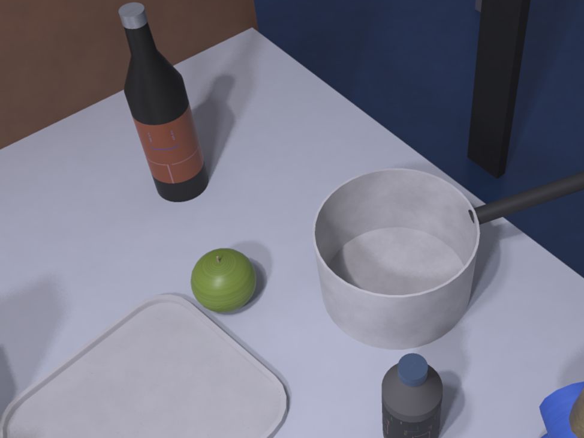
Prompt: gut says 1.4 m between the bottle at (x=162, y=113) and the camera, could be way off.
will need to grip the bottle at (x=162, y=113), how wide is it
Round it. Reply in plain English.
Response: That'd be about 0.07 m.

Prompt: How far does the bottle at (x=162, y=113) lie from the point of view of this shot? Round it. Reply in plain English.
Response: Depth: 0.99 m.

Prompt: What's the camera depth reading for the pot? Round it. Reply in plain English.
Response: Somewhere near 1.03 m.

